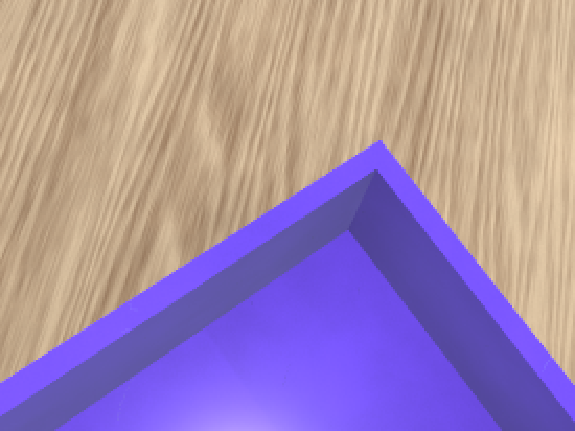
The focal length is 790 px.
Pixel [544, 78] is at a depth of 36.3cm.
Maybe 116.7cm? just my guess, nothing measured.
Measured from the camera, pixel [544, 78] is 36.3cm away.
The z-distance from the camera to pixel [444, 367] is 31.2cm.
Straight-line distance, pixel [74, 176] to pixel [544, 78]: 21.3cm.
